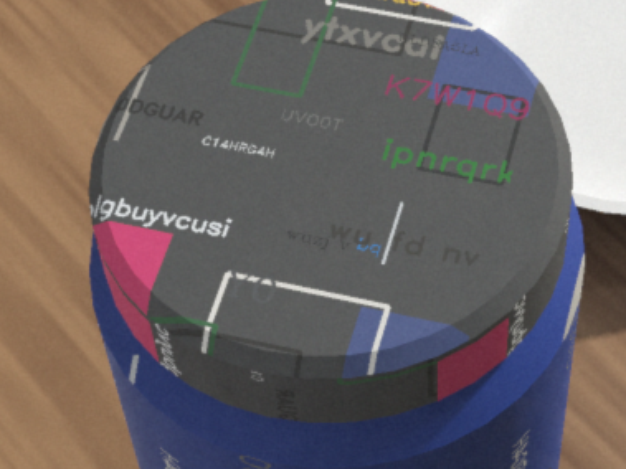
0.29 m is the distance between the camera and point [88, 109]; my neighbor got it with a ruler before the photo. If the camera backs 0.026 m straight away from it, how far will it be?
0.316 m
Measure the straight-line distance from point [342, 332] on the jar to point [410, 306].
0.007 m
